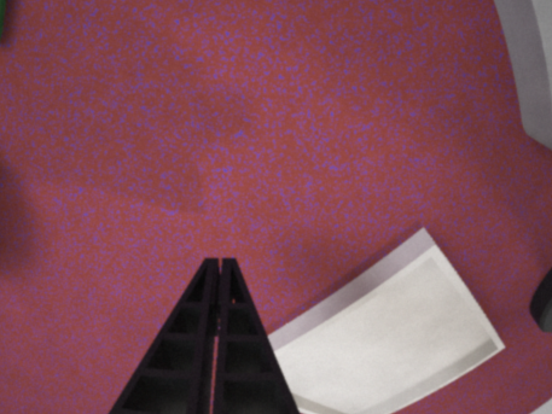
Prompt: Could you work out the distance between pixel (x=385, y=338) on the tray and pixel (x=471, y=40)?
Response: 18 centimeters.

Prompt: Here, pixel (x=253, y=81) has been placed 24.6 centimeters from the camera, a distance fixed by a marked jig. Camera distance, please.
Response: 24.6 centimeters.

